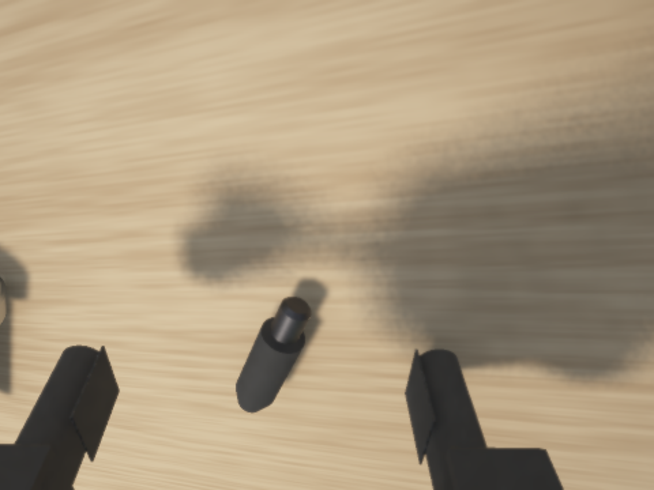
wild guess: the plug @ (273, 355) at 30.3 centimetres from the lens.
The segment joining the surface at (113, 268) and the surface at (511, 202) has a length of 13.4 centimetres.
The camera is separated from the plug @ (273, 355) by 14.5 centimetres.
